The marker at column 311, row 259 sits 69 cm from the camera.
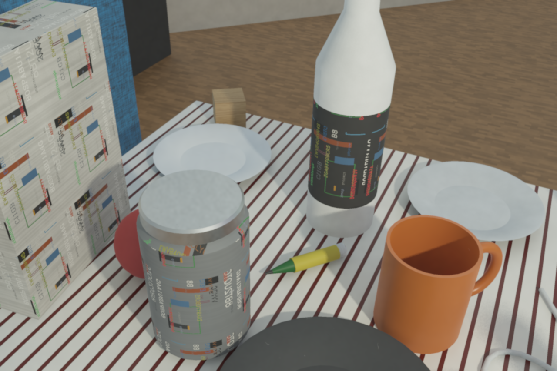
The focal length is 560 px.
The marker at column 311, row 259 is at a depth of 69 cm.
